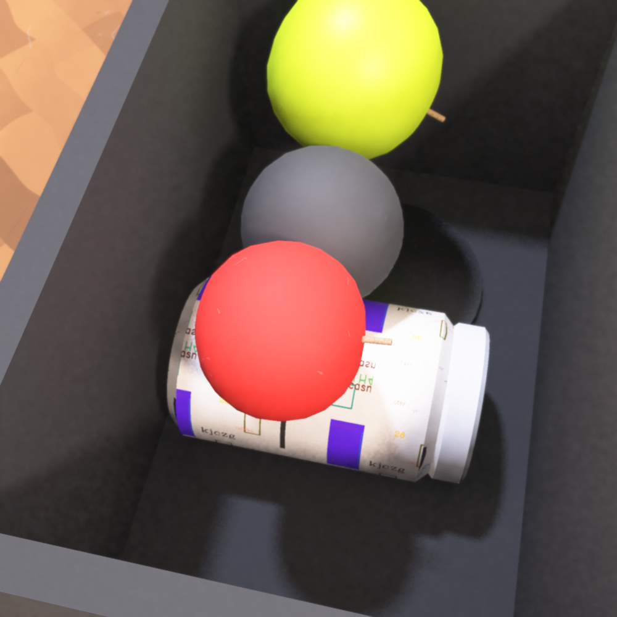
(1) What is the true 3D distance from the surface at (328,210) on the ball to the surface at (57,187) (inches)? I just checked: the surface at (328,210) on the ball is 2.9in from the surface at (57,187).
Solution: 2.9
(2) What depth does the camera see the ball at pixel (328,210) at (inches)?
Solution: 9.2
